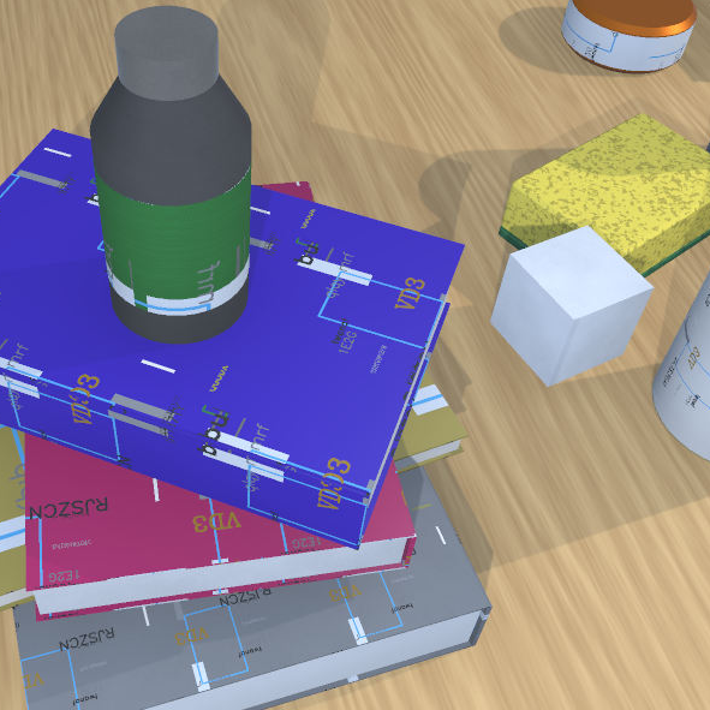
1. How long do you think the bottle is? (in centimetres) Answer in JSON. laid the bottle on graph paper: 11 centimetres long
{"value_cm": 11}
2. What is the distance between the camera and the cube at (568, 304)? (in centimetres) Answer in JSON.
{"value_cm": 43.5}
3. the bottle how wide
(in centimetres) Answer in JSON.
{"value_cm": 4.7}
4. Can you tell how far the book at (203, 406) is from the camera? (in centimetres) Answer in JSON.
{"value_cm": 32}
